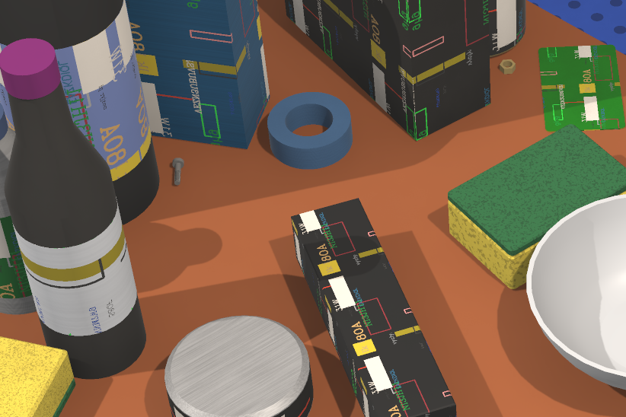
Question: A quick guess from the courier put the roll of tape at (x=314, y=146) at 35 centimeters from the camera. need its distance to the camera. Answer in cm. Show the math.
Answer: True size ~ 5.5 cm
Opposite edges: (268, 135), (351, 125)
Apparent size = sqrt((351 - 268)**2 + (135 - 125)**2) = 84 px
Focal length ~ 2040 px
Depth = focal length * true size / apparent size = 2040 * 5.5 / 84 = 133.6 cm
